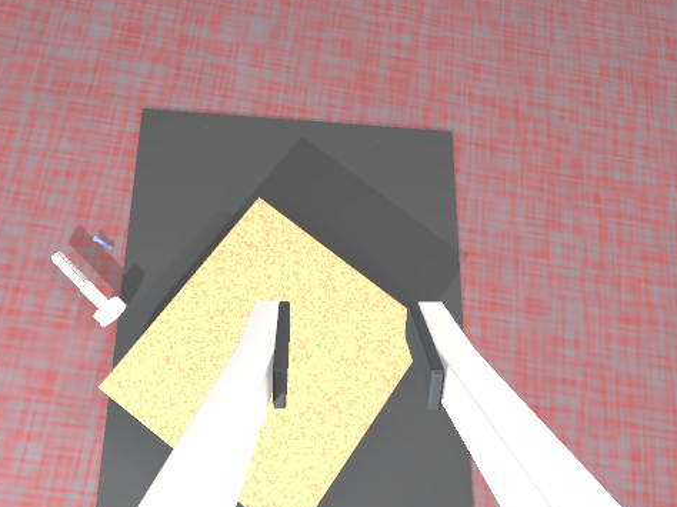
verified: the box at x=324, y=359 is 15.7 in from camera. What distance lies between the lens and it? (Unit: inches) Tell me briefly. Based on your figure, 15.7 in.
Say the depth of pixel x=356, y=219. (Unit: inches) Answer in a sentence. It's 18.8 in away.
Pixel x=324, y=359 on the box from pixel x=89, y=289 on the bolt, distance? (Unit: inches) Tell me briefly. 7.7 in
